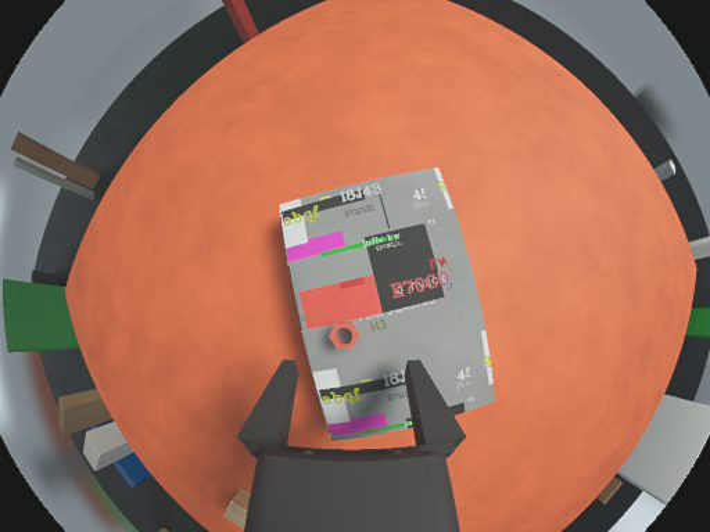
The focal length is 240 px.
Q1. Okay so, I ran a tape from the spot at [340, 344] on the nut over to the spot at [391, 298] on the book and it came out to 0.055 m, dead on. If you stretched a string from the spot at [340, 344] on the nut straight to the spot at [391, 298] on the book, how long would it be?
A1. 0.055 m.

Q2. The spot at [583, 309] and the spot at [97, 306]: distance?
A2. 0.748 m.

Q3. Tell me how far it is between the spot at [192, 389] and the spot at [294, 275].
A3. 0.212 m.

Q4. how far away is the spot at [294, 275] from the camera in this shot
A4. 0.205 m.

